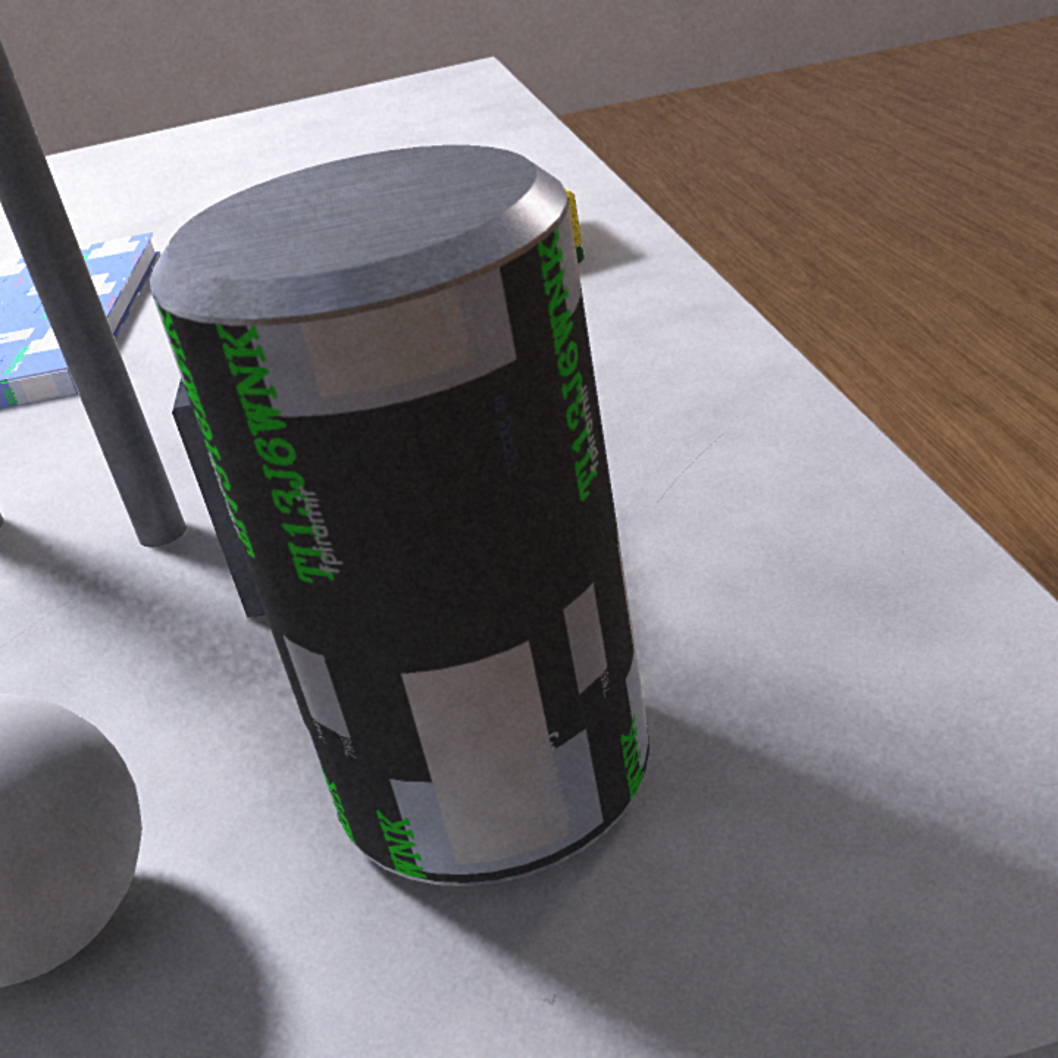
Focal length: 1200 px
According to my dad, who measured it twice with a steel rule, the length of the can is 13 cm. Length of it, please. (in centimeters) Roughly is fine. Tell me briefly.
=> Along its longest axis, the can measures 13 cm.
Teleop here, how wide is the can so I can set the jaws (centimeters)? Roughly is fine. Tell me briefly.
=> The physical width of the can comes out to 6 cm.
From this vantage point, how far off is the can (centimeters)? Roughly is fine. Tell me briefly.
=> The depth of the can is 17 cm.
